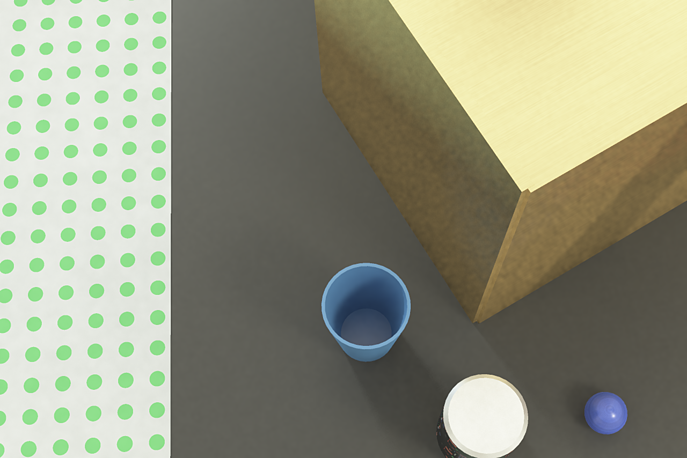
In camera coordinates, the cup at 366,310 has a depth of 108.8 cm.
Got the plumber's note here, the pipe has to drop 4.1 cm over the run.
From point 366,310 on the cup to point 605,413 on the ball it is 25.1 cm.
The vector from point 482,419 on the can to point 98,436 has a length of 116.7 cm.
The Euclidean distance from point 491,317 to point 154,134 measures 120.3 cm.
